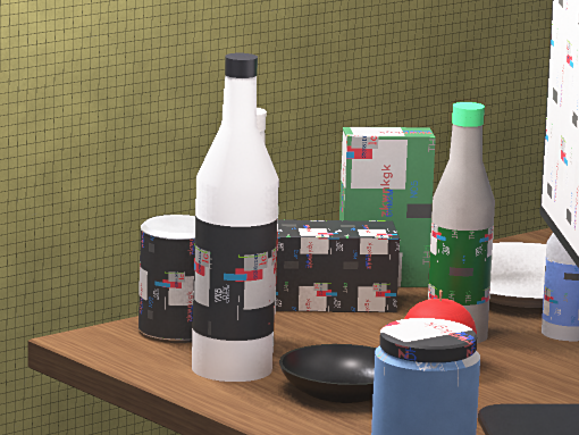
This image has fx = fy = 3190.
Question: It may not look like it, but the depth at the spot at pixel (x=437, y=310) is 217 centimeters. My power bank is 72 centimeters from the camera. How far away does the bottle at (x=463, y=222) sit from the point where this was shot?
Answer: 222 centimeters

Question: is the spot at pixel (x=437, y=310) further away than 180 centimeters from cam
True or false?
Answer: True

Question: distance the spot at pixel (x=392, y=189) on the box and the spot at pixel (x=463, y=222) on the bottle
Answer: 14 centimeters

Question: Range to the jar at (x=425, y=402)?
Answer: 195 centimeters

